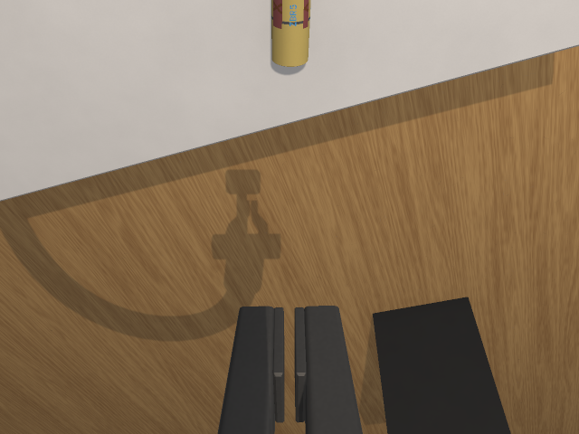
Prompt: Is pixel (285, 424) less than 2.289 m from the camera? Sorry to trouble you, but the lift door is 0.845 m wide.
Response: Yes

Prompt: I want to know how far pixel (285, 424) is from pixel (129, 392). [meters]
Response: 0.598 m

